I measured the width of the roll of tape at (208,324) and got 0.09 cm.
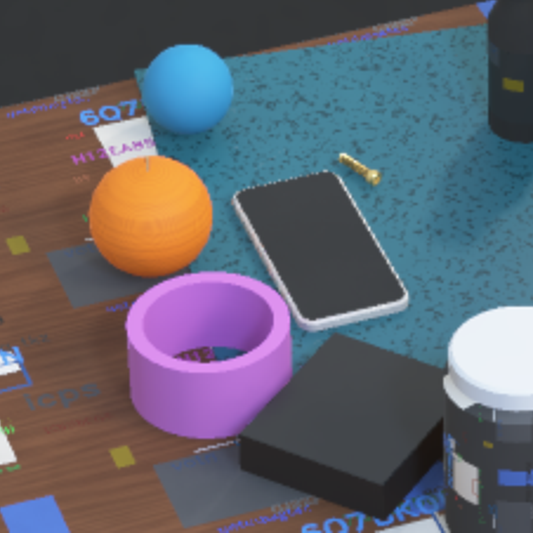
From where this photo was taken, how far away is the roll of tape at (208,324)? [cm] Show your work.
0.09 cm can't be right, so I'll go by the picture.
True size ≈ 9.3 cm
Endpoints: (128, 354), (291, 354)
Apparent size = 291 − 128 = 163 px
Focal length ≈ 4590 px
Depth = focal length × true size / apparent size = 4590 × 9.3 / 163 = 261.9 cm
